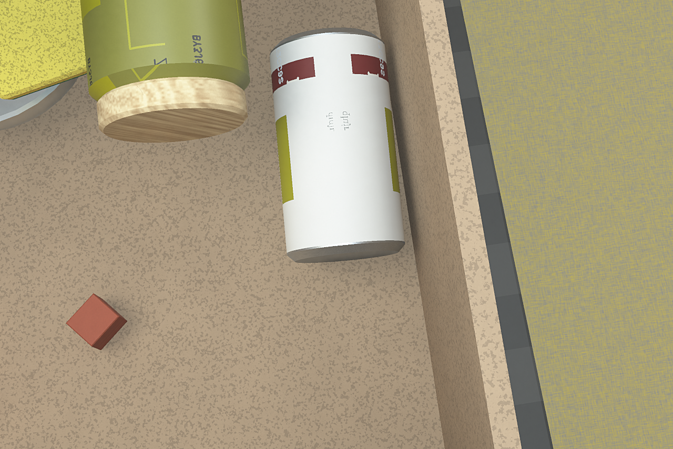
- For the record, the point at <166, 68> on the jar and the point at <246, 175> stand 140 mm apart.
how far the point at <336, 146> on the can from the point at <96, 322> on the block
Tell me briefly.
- I get 167 mm.
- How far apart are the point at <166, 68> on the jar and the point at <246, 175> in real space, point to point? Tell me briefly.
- It's 140 mm, as stated.
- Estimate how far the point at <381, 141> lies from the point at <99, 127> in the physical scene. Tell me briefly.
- 147 mm
